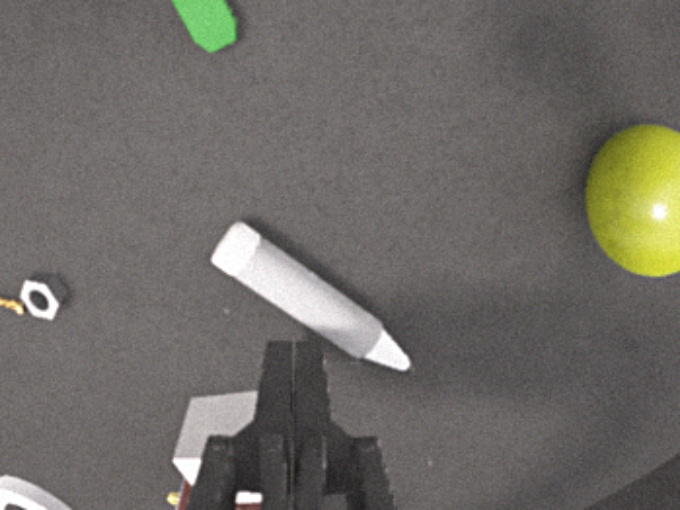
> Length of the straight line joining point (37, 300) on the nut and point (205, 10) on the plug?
About 15.1 centimeters, straight-line.
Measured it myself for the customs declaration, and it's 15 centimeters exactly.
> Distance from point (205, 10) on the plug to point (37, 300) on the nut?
Straight line: 15 centimeters.
